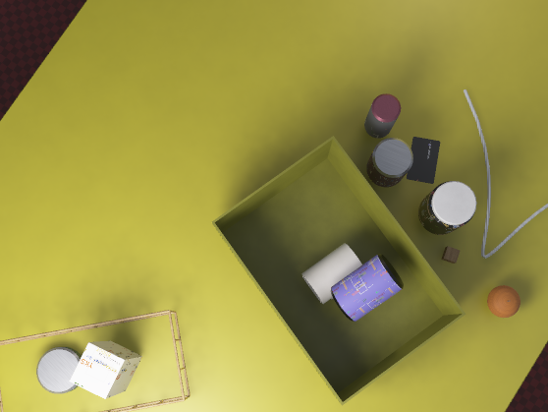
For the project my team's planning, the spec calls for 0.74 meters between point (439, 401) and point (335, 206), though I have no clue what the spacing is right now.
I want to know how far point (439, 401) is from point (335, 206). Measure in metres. 0.42 meters.
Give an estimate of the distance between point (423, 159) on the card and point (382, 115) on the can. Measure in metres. 0.17 meters.
